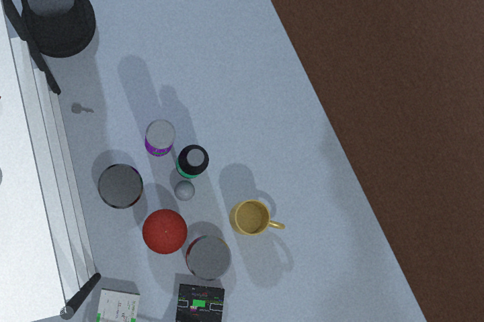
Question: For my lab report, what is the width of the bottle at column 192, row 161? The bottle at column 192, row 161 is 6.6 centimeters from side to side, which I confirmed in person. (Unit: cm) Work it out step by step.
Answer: Physical span ≈ 6.6 cm (from the question)
Answer: 6.6 cm
